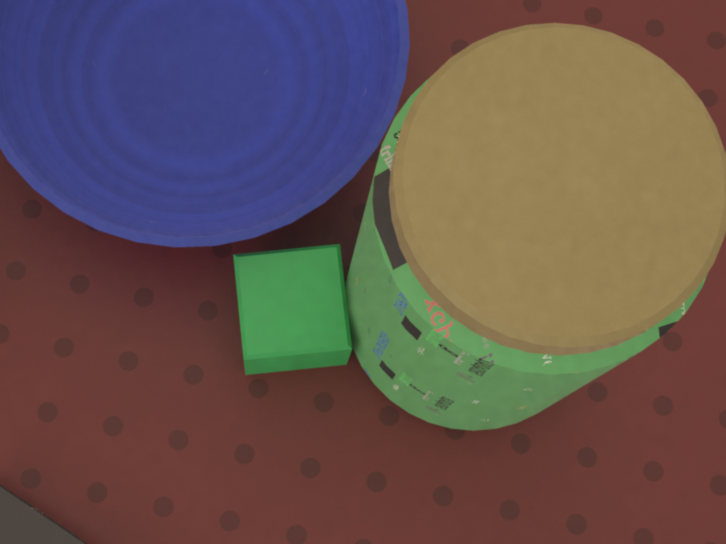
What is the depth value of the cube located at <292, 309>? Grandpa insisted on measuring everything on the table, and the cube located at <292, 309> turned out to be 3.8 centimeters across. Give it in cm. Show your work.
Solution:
Real span = 3.8 cm (from the question)
Edges: (239, 314), (346, 304)
Apparent span = √((346 - 239)² + (314 - 304)²) = 107 px
Focal length ≈ 1320 px
Distance = focal length · real span / apparent span = 1320 · 3.8 / 107 = 46.9 cm
